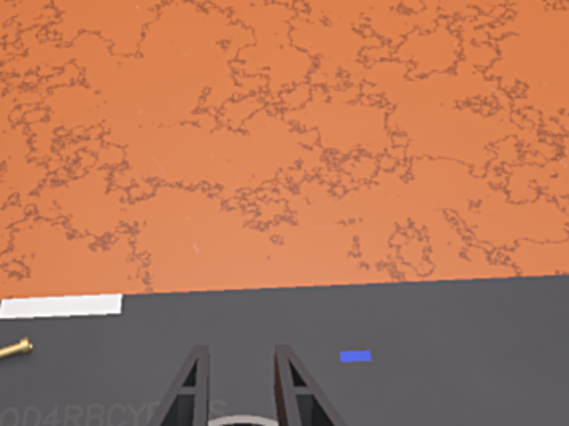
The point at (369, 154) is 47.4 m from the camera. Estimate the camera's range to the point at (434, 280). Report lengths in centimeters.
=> 41.9cm.
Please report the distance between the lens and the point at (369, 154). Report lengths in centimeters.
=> Roughly 47.4cm. The 47.4 m figure must have the wrong number or unit.
